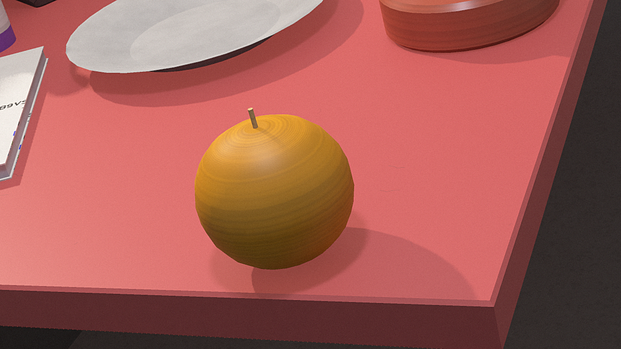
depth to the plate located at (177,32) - 85.9 cm.
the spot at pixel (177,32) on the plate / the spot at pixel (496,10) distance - 28.6 cm.
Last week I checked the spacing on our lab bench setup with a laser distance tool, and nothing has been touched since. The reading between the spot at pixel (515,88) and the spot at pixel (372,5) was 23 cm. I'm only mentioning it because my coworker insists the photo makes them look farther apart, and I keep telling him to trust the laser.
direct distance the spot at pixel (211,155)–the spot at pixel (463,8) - 27.7 cm.
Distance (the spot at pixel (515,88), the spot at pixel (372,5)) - 23 cm.
